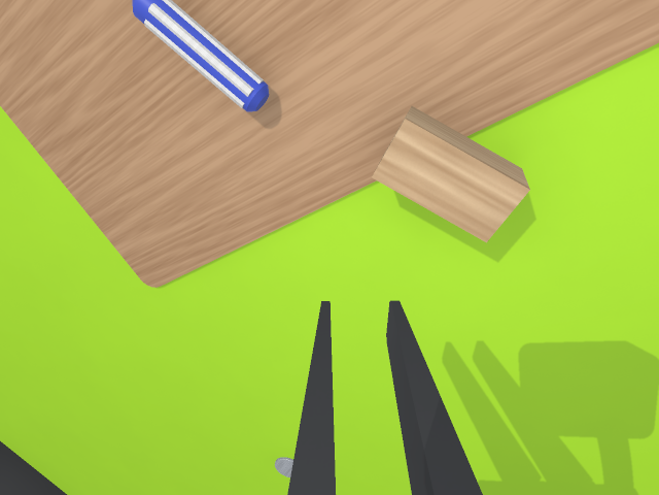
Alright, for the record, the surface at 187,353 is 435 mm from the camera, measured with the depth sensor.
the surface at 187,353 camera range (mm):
435
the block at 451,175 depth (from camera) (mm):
241
